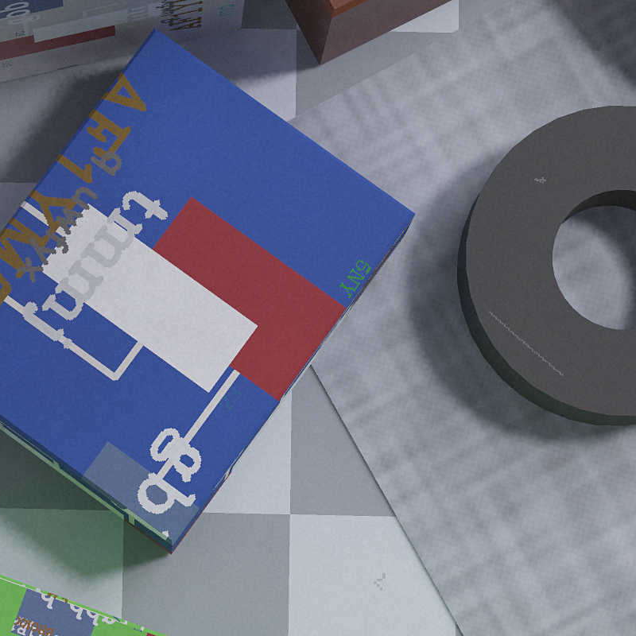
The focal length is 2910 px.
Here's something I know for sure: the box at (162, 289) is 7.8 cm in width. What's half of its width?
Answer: 3.9 cm.
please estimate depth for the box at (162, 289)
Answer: 68.9 cm.
